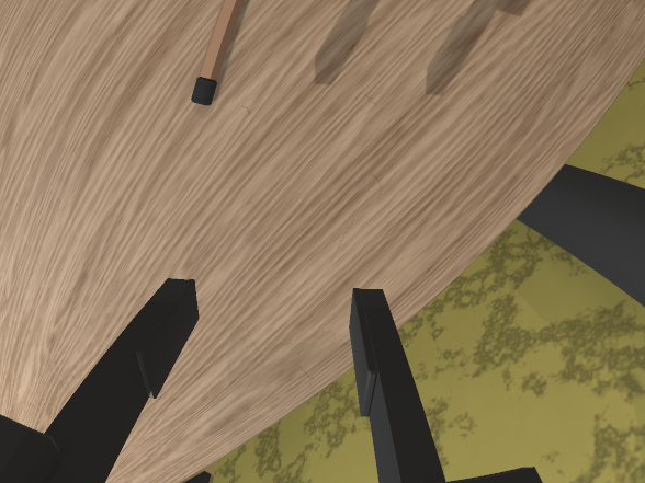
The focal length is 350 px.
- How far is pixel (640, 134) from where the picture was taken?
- 328 millimetres
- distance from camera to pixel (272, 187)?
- 163 millimetres
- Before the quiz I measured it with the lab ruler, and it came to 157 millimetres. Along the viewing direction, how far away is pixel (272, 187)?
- 157 millimetres
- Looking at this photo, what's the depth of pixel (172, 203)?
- 159 millimetres
